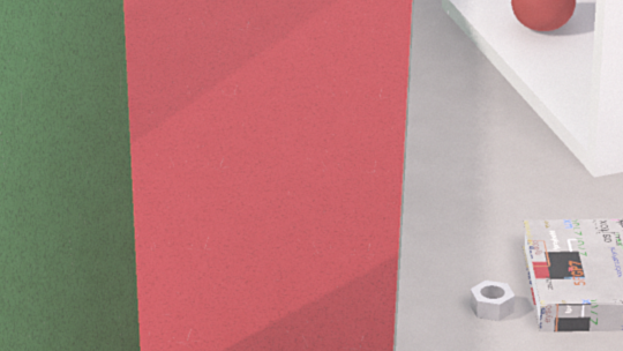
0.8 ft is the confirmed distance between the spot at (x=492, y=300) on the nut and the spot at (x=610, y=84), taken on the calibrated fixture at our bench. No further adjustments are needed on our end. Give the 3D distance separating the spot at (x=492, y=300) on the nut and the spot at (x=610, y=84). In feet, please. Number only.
0.8

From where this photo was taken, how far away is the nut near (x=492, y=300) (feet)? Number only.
5.6

